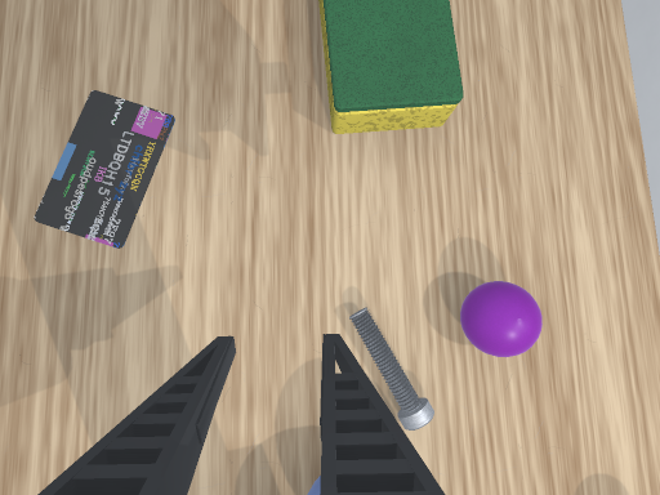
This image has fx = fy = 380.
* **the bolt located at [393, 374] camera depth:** 8 in
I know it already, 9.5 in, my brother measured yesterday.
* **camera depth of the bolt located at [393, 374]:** 9.5 in
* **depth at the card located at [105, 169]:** 10.5 in
